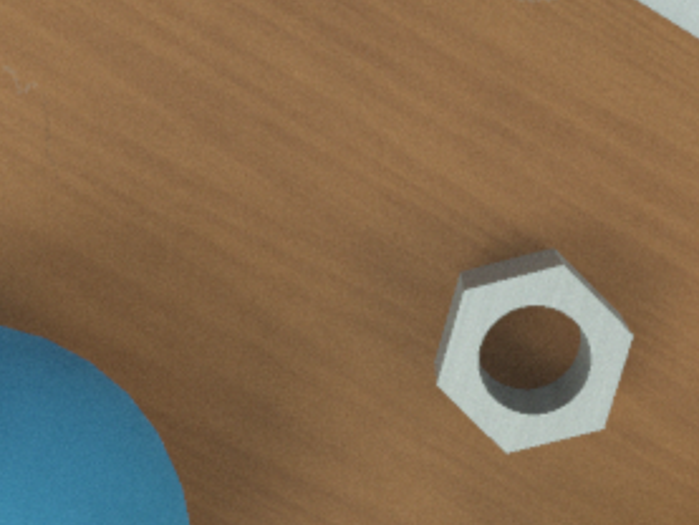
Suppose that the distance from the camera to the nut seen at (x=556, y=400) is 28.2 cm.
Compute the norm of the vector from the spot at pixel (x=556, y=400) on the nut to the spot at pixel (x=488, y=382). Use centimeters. 1.3 cm.
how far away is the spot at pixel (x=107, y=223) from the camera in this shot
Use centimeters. 28.9 cm.
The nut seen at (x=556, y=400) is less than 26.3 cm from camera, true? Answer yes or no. No.
